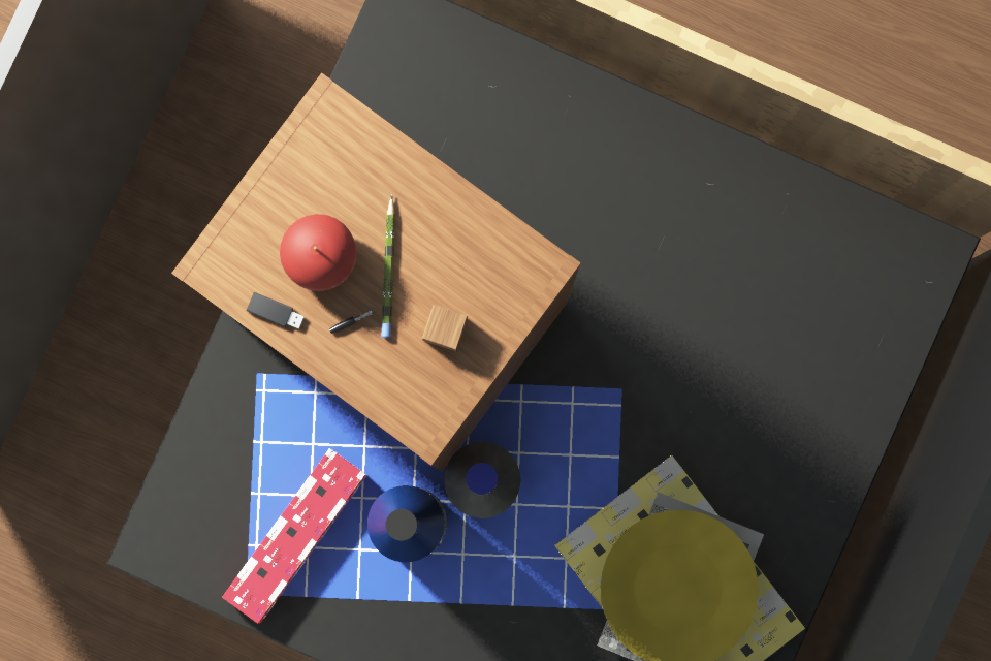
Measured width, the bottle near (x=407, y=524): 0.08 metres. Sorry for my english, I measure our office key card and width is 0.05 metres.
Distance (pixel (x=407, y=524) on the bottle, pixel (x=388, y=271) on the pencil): 0.29 metres
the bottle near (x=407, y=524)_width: 0.08 metres
